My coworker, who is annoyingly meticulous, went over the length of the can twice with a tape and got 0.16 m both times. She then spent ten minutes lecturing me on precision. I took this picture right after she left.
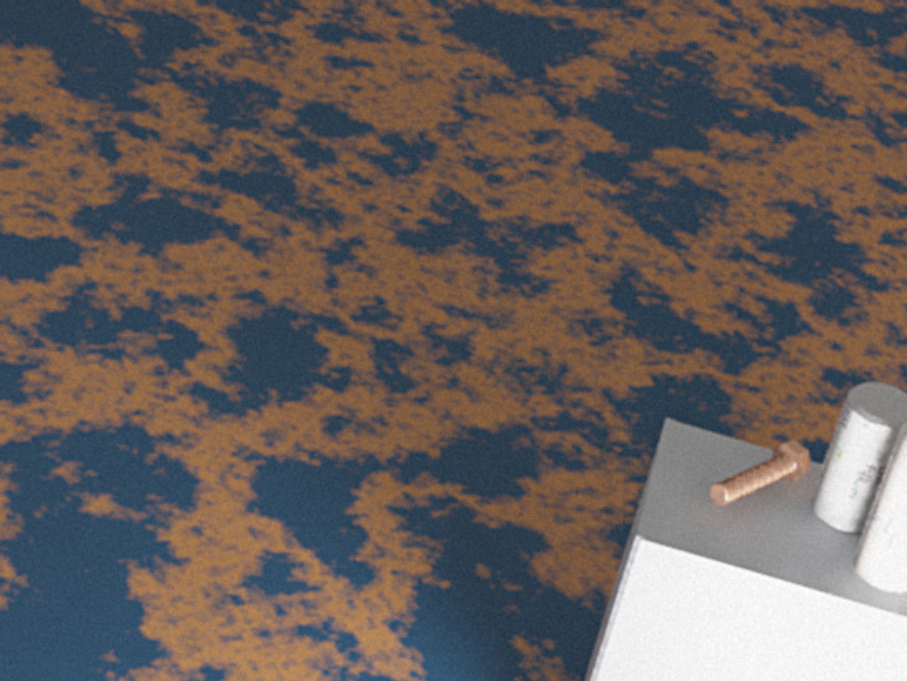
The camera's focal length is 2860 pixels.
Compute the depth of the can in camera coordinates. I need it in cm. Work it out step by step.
Actual span = 16.0 cm, as given
Edges: (827, 525), (889, 385)
Apparent span = √((889 - 827)² + (525 - 385)²) = 153 px
Distance = focal length · actual span / apparent span = 2860 · 16.0 / 153 = 299.1 cm
